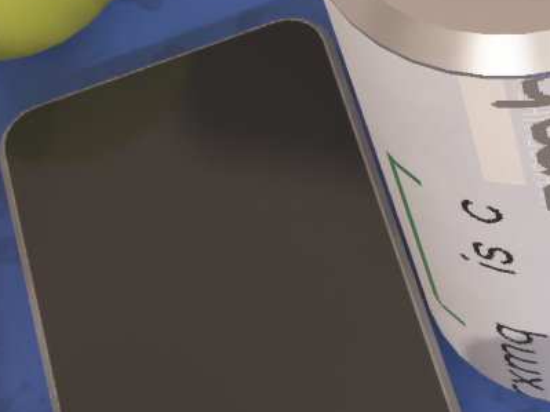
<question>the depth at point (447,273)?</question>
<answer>32.9cm</answer>
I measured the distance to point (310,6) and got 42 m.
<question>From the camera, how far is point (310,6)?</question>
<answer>42 m can't be right. It looks like about 42.2cm.</answer>
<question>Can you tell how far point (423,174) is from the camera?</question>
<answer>29.7cm</answer>
